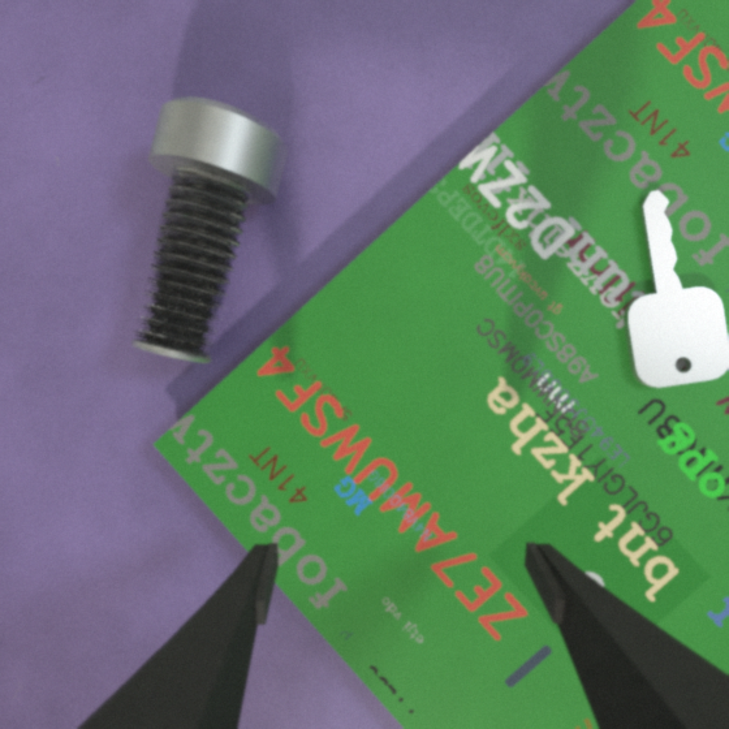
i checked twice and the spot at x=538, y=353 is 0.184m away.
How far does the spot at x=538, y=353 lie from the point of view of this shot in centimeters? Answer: 18.4 centimetres.
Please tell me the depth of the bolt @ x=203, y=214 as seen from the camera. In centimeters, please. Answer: 17.2 centimetres.
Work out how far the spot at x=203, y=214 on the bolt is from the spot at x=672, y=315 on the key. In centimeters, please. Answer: 15 centimetres.
